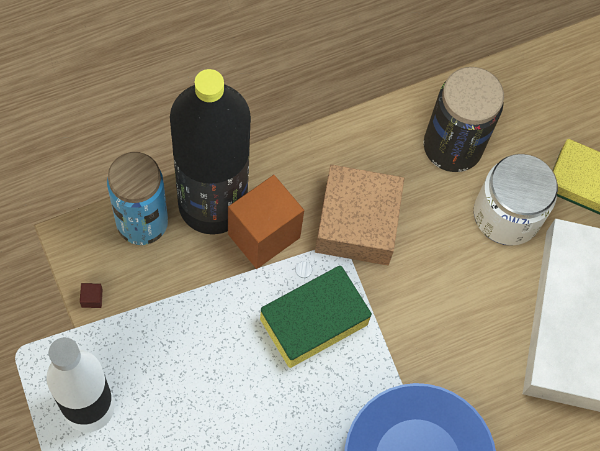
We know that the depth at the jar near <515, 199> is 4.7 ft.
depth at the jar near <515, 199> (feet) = 4.7
